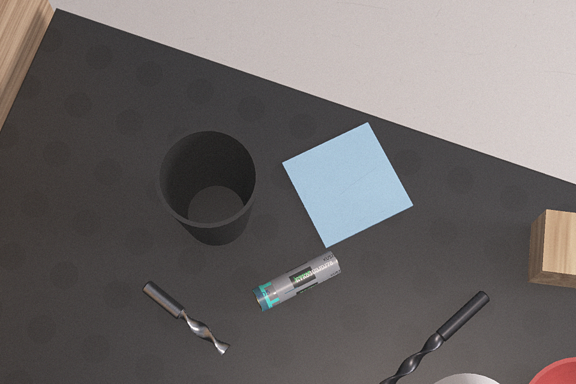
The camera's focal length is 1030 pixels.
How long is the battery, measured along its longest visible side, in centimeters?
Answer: 6.6 centimeters
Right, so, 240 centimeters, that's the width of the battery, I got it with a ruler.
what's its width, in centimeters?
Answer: That 240 centimeters doesn't fit this picture. I'd estimate 1.7 centimeters.
